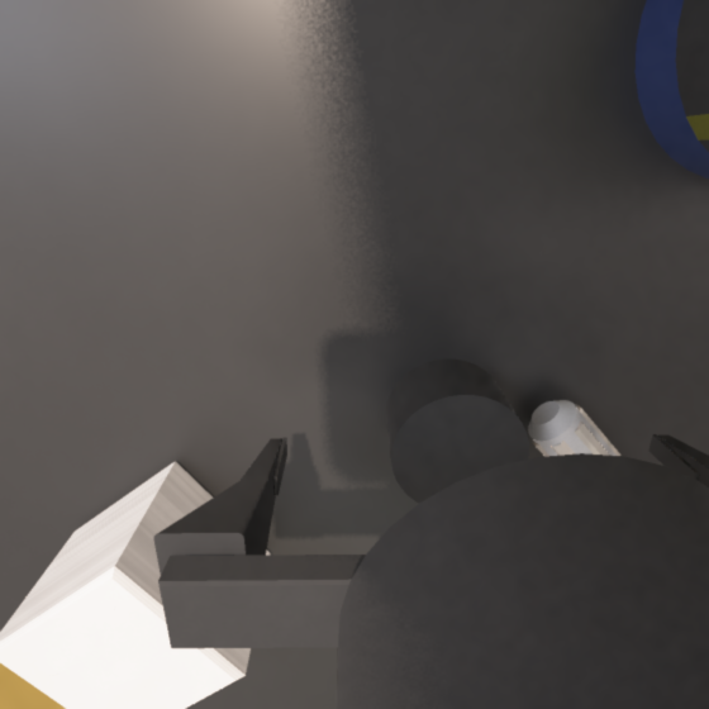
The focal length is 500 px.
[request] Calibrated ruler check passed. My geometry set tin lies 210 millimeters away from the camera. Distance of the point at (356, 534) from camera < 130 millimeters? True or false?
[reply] False
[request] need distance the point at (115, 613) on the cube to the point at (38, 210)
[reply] 96 millimeters
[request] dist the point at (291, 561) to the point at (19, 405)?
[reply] 107 millimeters
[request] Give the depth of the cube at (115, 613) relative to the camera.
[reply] 111 millimeters
